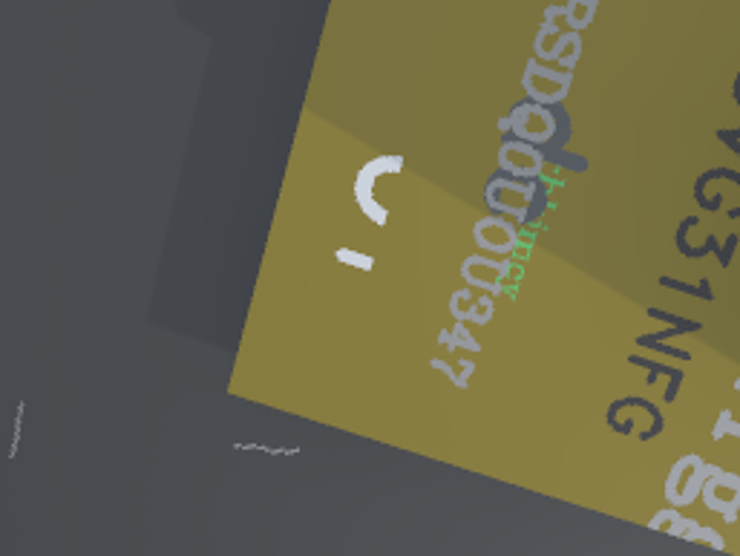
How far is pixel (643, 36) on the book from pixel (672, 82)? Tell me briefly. Roughly 0.7 centimetres.
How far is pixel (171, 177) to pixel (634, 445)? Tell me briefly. approx 8.3 centimetres
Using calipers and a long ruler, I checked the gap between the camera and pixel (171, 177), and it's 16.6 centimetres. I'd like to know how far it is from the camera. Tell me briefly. 16.6 centimetres from the camera.
